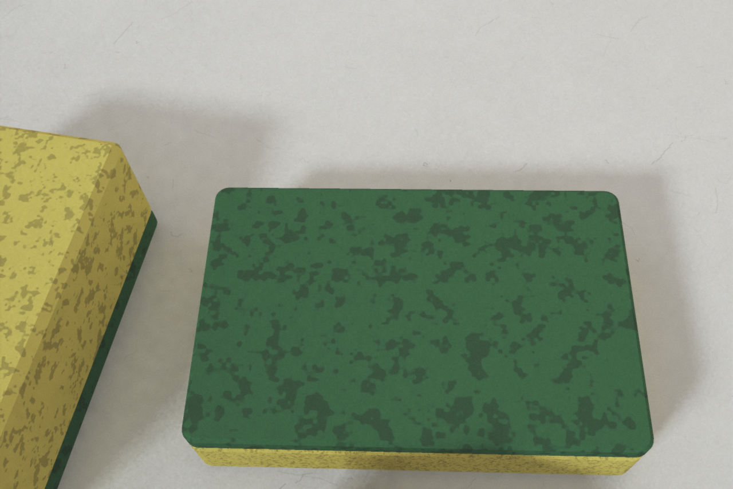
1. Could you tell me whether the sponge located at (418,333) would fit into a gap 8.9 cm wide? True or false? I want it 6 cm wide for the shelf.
True.
